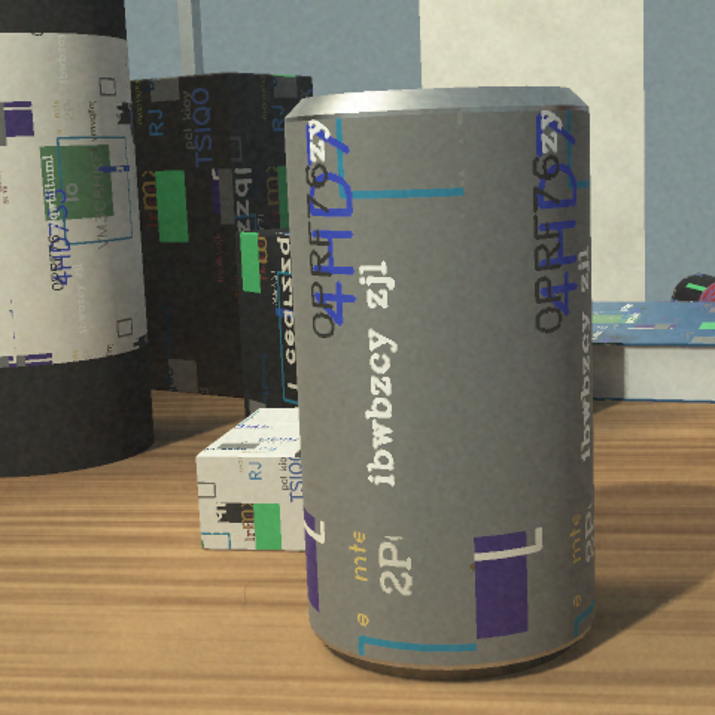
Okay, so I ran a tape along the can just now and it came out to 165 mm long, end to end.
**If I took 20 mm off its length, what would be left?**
145 mm.

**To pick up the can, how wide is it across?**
86 mm.

